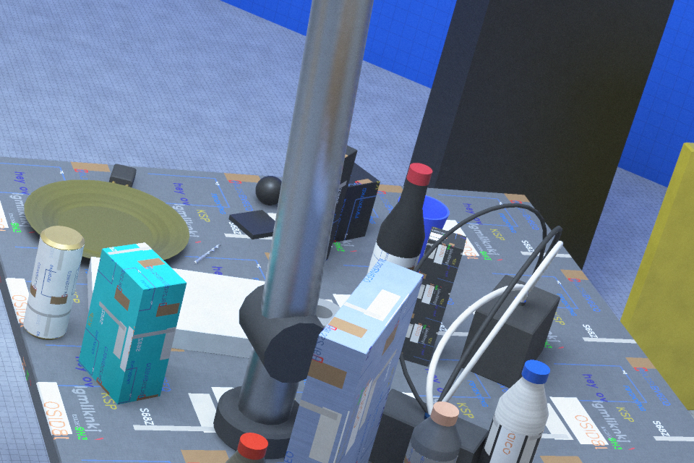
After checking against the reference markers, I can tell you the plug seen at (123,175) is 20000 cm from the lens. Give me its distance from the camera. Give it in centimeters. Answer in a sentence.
About 273 cm, going by the photo. Is 20000 cm a typo?
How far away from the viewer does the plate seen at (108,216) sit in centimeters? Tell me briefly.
265 cm.
